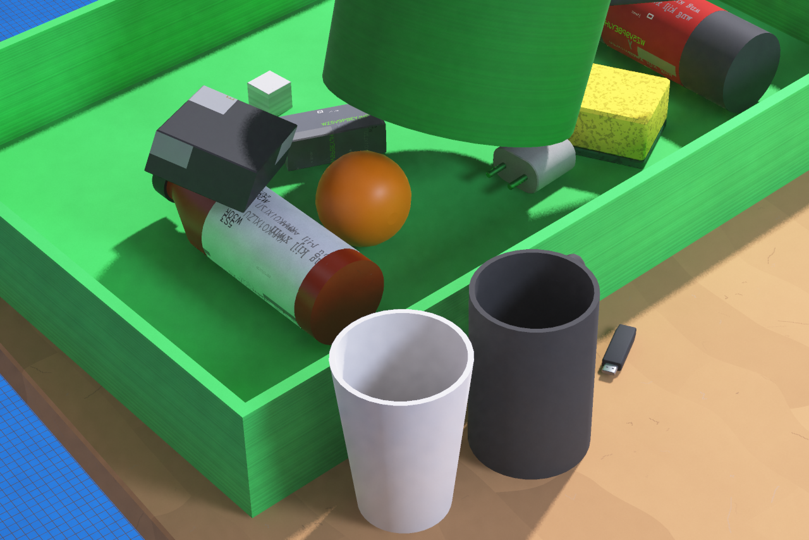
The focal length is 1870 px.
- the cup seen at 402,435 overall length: 11.9 cm
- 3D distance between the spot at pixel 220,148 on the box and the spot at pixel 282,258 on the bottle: 7.7 cm
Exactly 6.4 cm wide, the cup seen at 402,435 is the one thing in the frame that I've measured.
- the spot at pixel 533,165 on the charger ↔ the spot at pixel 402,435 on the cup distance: 31.6 cm
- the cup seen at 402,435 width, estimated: 6.4 cm
